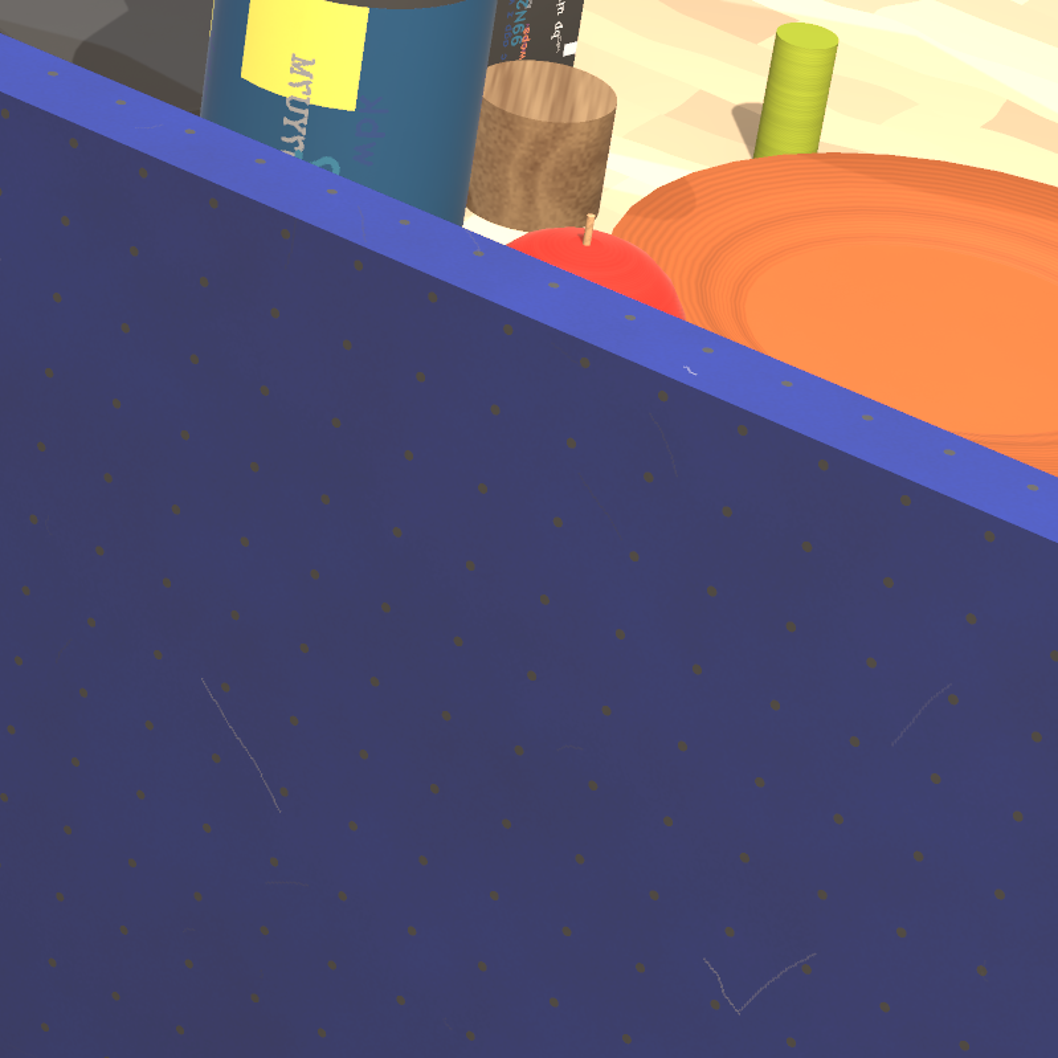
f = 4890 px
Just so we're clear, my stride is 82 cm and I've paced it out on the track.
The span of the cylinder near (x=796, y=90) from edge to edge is 2 cm.
